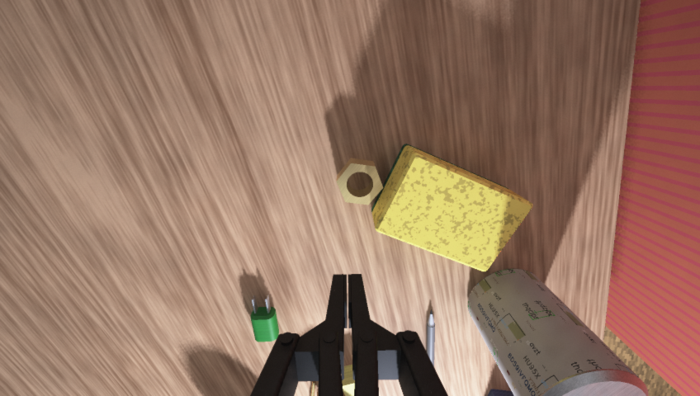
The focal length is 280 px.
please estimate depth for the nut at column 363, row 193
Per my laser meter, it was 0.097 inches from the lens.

0.097 inches can't be right. It looks like about 8.9 inches.

